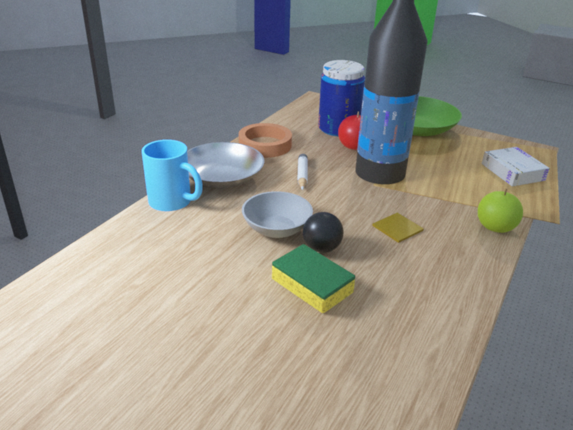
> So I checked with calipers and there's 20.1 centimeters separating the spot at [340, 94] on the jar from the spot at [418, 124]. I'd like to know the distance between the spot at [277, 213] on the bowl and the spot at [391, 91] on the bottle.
The distance from the spot at [277, 213] on the bowl to the spot at [391, 91] on the bottle is 25.6 centimeters.
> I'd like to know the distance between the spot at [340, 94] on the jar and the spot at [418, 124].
Measured in 3D, the distance from the spot at [340, 94] on the jar to the spot at [418, 124] is 20.1 centimeters.
